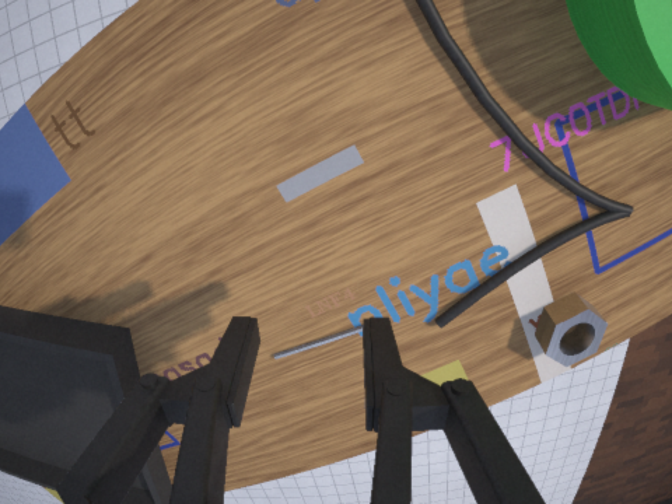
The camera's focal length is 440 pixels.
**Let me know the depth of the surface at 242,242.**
192 mm

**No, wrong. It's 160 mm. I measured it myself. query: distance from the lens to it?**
160 mm

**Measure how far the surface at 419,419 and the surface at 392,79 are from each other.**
103 mm

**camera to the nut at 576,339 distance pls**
172 mm

